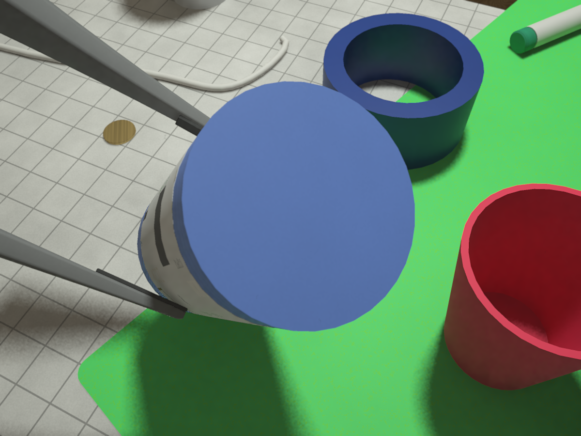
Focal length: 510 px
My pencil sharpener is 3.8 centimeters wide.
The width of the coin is 2.3 centimeters.
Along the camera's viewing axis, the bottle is 12.9 centimeters out.
